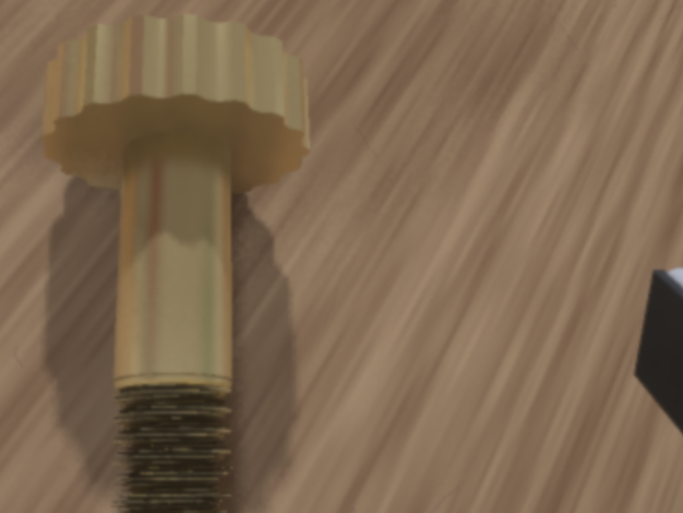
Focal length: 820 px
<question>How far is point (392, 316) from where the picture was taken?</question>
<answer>Around 181 mm.</answer>
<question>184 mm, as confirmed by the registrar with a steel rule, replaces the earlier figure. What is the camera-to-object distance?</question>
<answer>Based on your figure, 184 mm.</answer>
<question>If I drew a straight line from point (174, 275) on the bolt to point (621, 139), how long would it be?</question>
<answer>It comes to 141 mm.</answer>
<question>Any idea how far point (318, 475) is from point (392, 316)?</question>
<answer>38 mm</answer>
